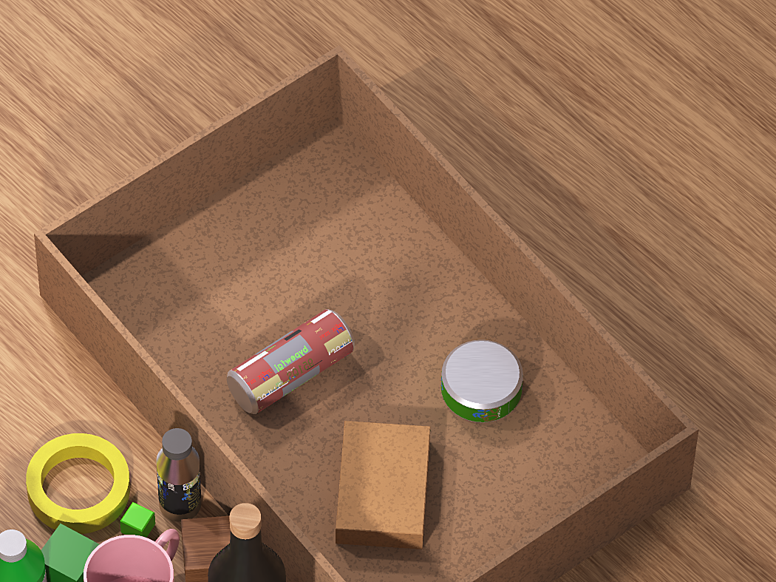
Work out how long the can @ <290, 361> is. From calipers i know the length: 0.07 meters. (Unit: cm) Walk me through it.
Physical span = 7.0 cm (your figure)
Answer: 7.0 cm
